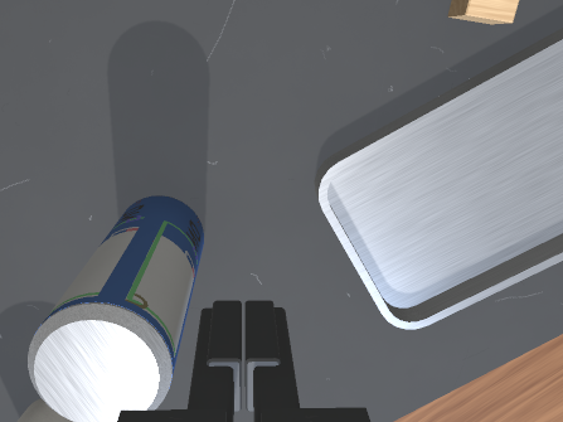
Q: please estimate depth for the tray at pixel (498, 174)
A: approx. 300 mm
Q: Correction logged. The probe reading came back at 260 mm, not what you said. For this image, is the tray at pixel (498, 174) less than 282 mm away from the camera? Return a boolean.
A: true
